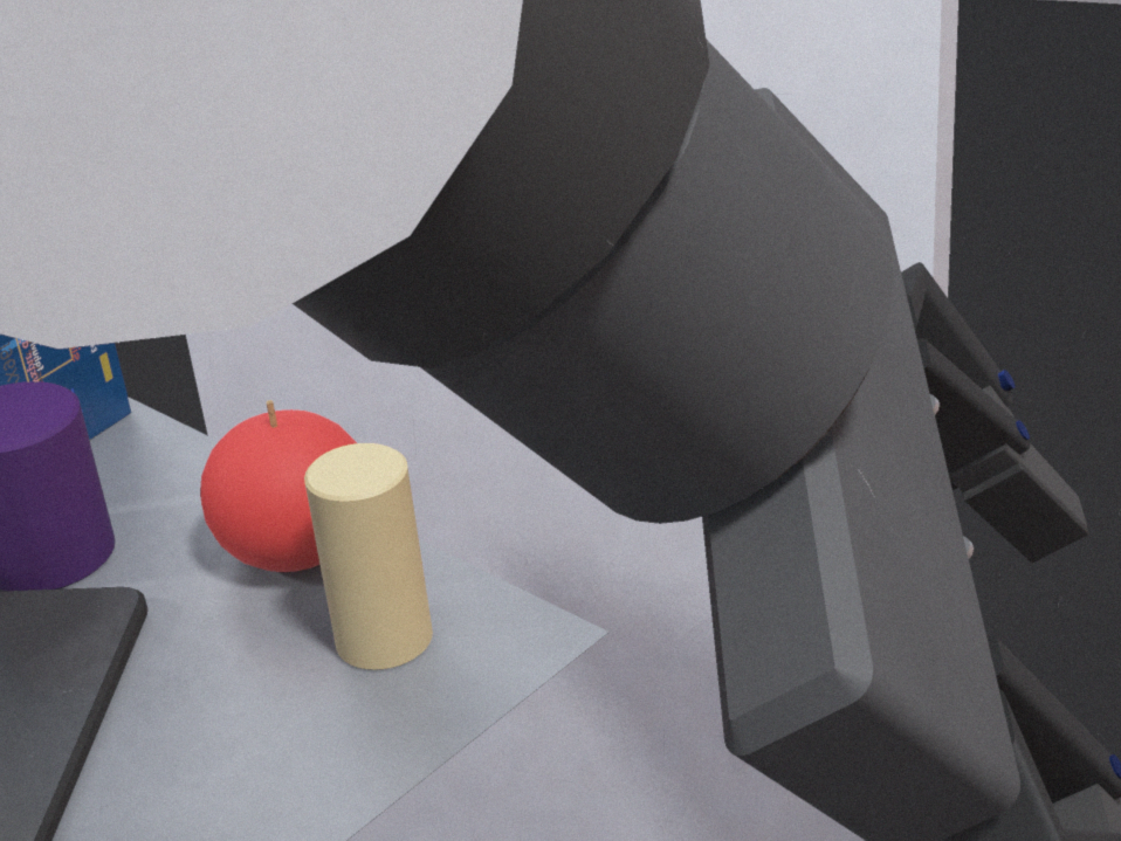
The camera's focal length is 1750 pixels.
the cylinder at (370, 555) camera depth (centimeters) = 57.4
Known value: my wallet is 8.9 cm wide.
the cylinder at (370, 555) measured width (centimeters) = 3.2
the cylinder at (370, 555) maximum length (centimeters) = 7.8
